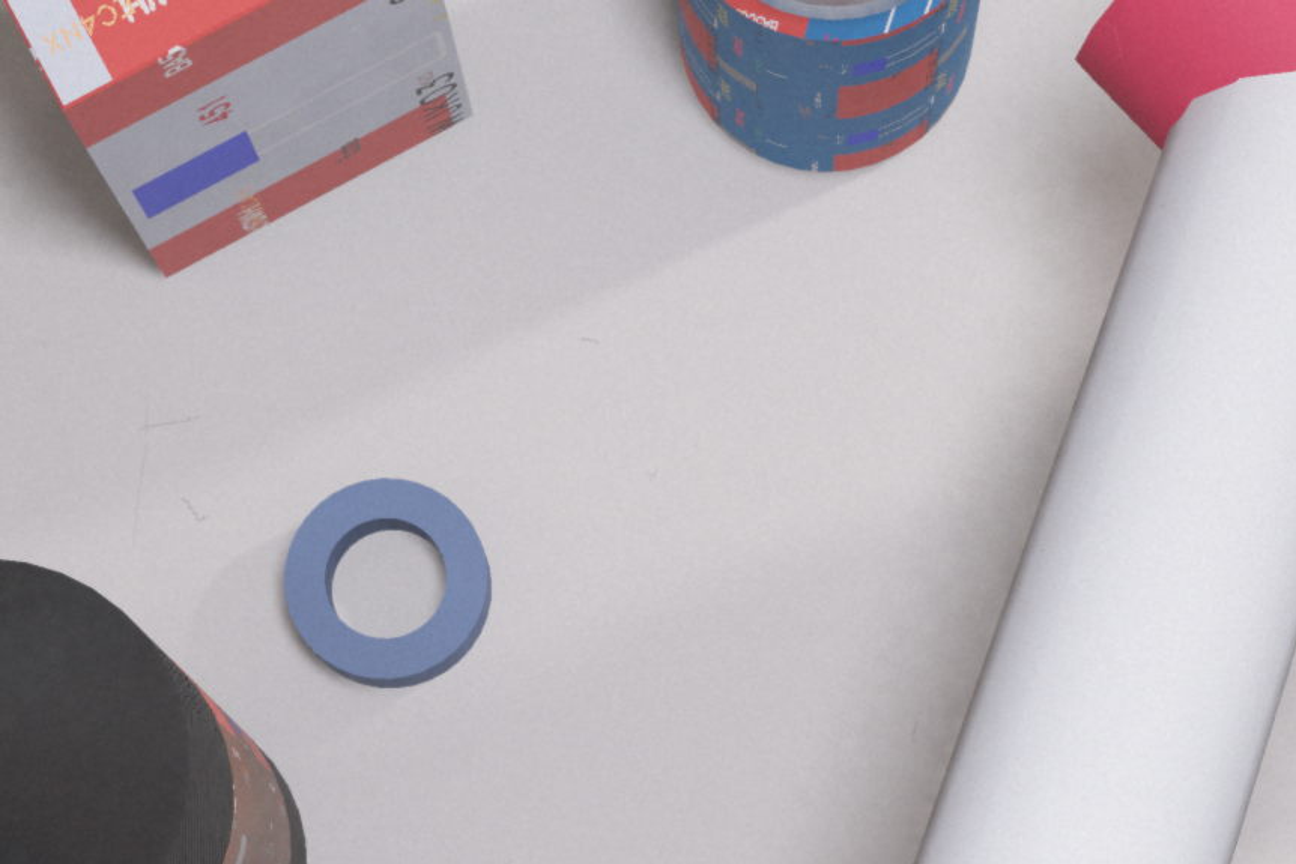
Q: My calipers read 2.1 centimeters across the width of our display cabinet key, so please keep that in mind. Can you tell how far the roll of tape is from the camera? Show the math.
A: Actual span ~ 5.3 cm
Edge pixels: (291, 615), (483, 551)
Apparent span = sqrt((483 - 291)**2 + (615 - 551)**2) = 202 px
Focal length ~ 4190 px
Distance = focal length * actual span / apparent span = 4190 * 5.3 / 202 = 109.9 cm
